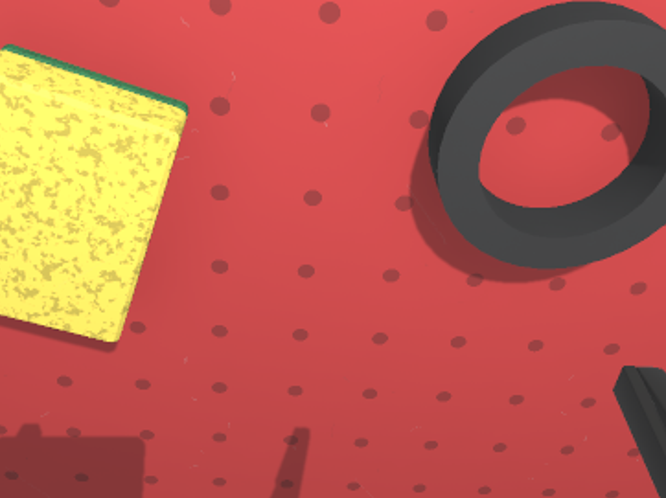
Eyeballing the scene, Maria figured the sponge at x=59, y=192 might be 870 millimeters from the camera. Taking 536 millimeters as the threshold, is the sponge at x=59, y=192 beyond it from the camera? no
